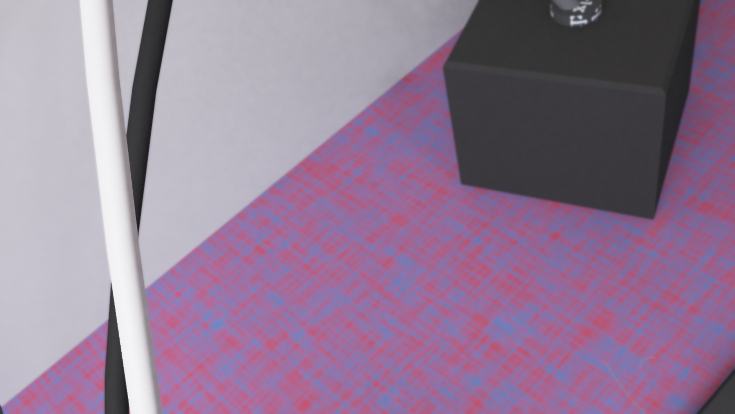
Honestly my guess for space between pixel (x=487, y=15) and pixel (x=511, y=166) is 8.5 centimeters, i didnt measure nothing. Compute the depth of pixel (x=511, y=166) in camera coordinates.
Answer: 38.2 centimeters
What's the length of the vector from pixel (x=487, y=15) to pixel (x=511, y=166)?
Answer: 6.8 centimeters
